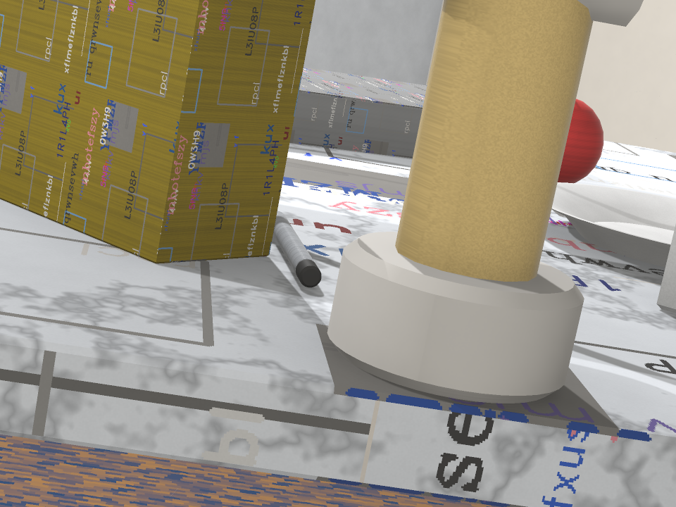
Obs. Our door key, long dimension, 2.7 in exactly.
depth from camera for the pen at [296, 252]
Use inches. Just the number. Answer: 22.7
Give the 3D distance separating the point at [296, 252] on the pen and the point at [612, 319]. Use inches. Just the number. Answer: 5.1
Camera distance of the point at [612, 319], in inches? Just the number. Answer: 23.6
